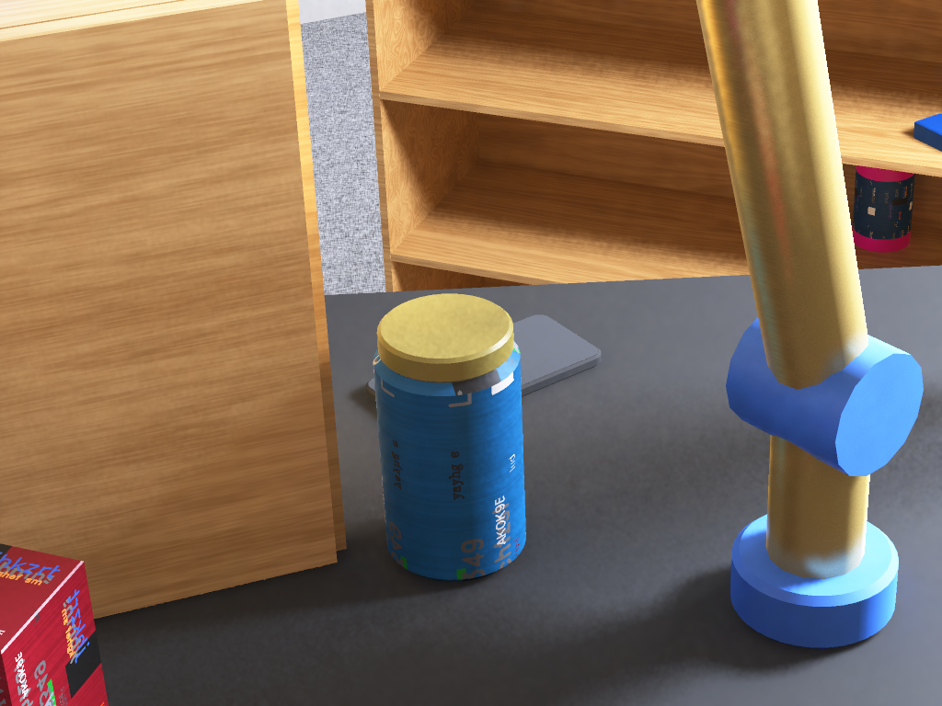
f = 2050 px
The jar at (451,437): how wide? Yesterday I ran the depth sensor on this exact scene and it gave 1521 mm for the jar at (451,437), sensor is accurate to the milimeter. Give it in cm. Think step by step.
Depth ≈ 152.1 cm (given)
Edges: (379, 440), (522, 435)
Size in pixels = sqrt((522 - 379)^2 + (440 - 435)^2) = 143 px
Actual size = depth * size in pixels / focal length = 152.1 * 143 / 2050 = 10.6 cm
